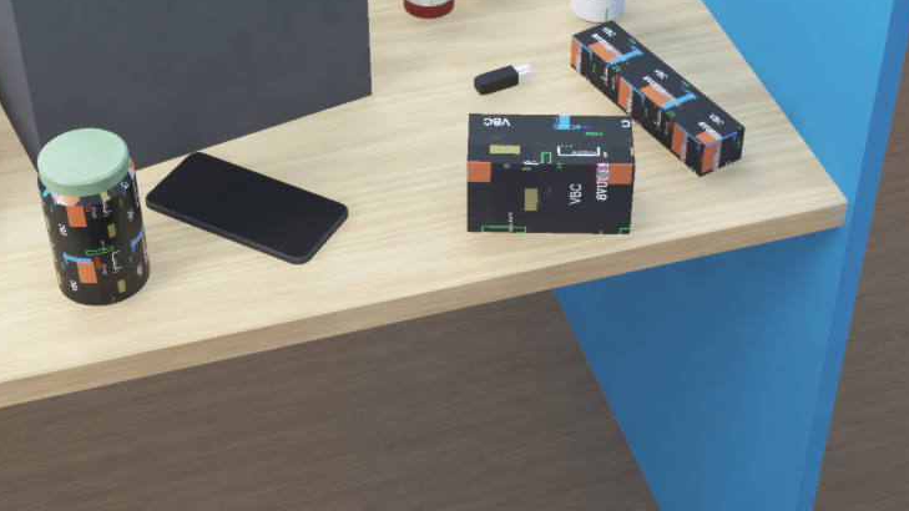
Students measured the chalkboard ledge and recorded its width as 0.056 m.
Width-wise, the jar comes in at 0.07 m.
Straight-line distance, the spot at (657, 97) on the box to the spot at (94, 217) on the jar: 0.5 m.
